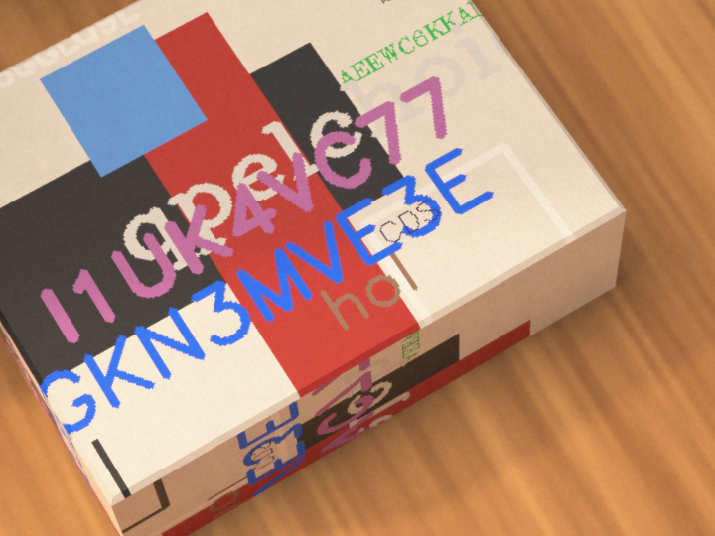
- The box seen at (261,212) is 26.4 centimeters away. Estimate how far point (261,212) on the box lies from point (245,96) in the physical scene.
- Approx. 1.5 centimeters
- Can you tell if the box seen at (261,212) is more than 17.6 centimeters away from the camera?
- Yes
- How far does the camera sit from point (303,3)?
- Approx. 27.6 centimeters
